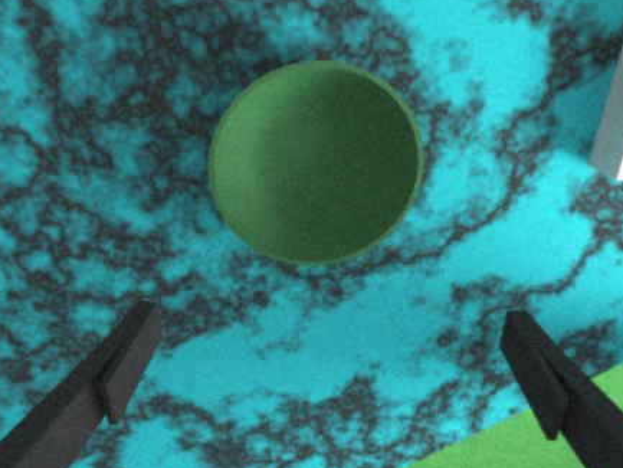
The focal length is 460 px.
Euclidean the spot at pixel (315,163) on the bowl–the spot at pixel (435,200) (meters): 0.084
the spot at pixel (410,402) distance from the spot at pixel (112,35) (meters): 0.339
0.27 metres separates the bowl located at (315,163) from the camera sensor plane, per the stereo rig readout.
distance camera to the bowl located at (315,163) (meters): 0.27
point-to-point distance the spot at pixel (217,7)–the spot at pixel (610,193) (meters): 0.273
